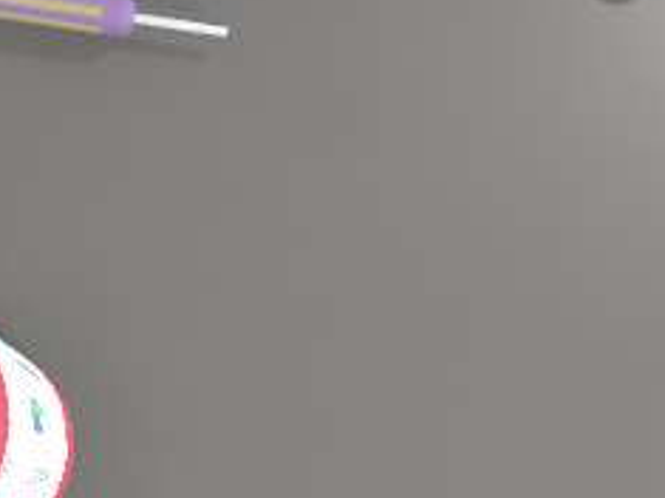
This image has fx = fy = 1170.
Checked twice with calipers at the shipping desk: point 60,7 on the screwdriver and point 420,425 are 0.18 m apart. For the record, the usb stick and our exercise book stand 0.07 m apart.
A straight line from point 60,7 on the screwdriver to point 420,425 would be 0.18 m long.
